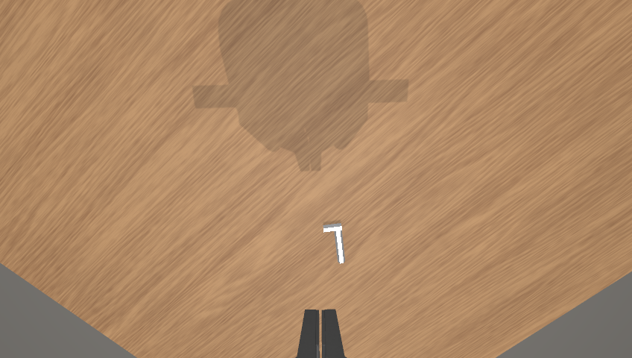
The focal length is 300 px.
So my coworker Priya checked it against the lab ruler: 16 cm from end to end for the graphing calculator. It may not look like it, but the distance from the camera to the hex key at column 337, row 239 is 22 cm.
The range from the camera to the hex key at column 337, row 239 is 22 cm.
